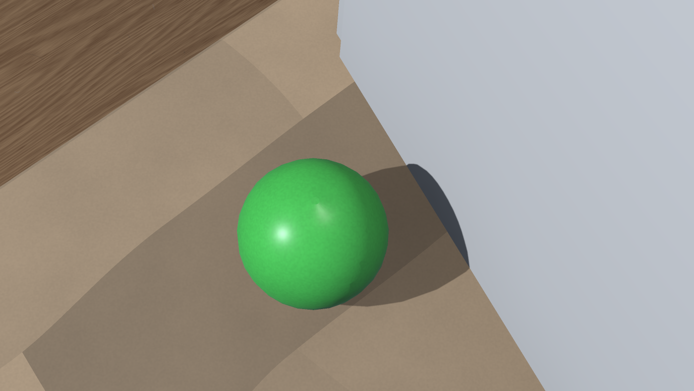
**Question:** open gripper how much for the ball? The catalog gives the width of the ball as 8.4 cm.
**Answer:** 8.4 cm.

